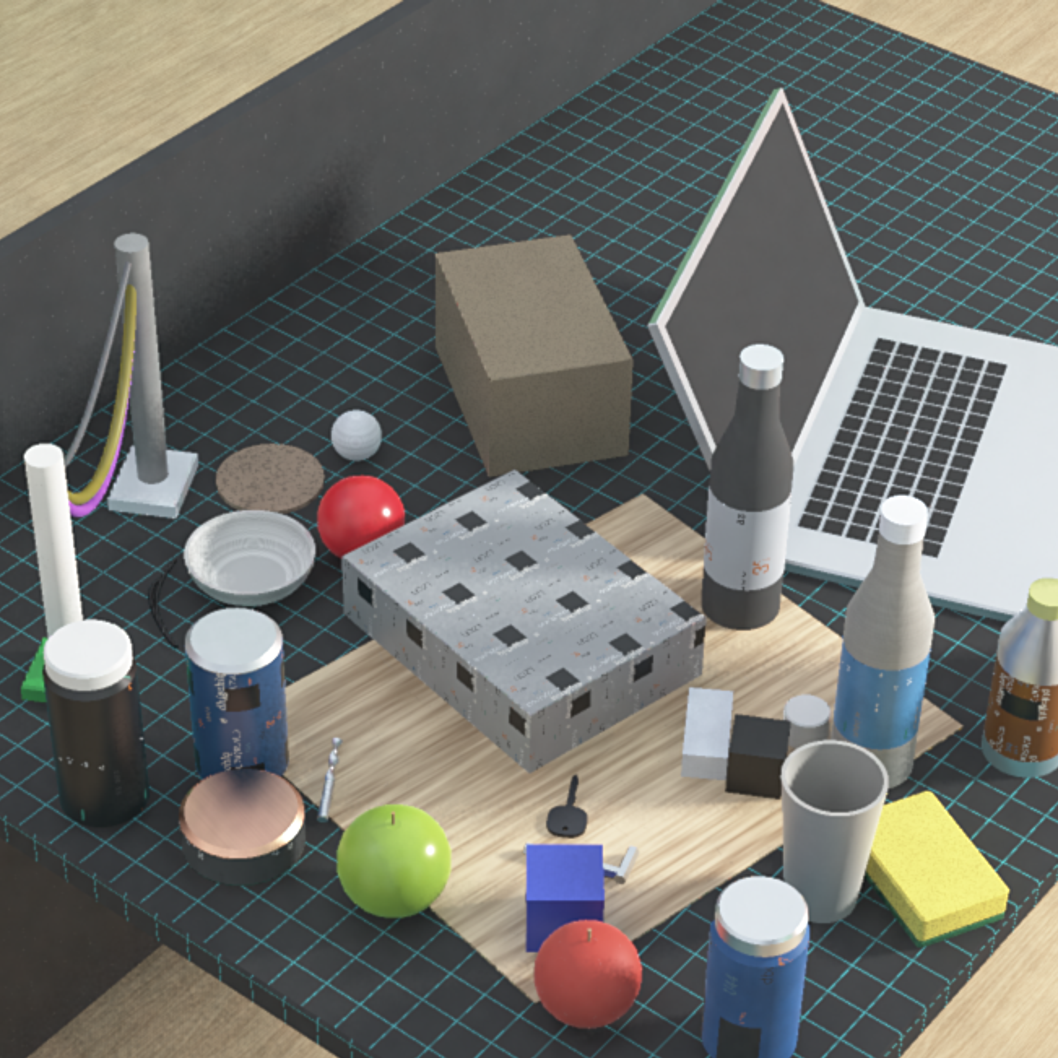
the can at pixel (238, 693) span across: 0.06m.
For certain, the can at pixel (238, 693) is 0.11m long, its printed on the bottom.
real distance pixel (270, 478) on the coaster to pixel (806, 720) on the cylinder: 0.5m.
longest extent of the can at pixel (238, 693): 0.11m.
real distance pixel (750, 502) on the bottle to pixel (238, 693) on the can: 0.4m.
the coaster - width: 0.08m.
